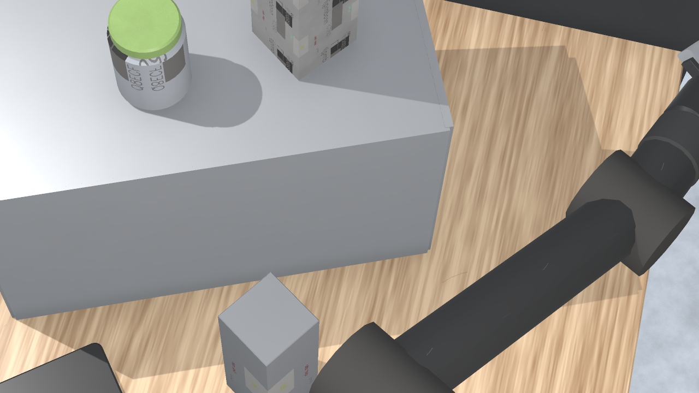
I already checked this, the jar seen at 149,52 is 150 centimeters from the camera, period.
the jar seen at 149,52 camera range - 150 centimeters
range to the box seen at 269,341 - 160 centimeters
